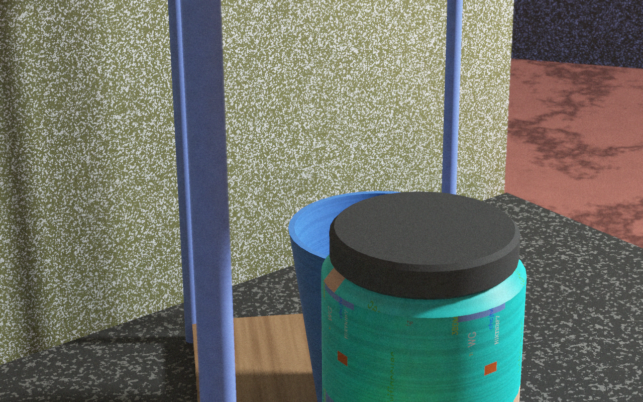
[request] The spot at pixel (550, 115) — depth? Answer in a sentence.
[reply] The depth is 307 centimeters.
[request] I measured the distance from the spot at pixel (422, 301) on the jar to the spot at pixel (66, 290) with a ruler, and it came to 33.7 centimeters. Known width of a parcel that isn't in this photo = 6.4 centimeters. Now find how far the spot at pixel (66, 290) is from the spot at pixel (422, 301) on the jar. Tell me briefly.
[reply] Based on your figure, 33.7 centimeters.
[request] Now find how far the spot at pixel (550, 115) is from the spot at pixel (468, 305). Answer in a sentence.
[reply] It comes to 261.6 centimeters.
